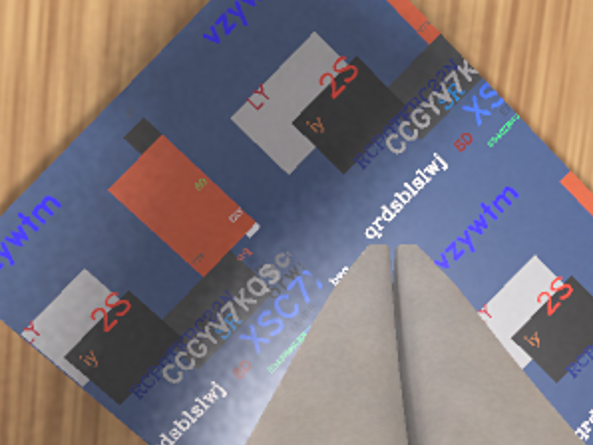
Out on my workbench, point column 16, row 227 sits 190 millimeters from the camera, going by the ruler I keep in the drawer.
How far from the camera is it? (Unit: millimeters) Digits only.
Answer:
190
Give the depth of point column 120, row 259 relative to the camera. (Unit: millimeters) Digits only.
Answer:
193
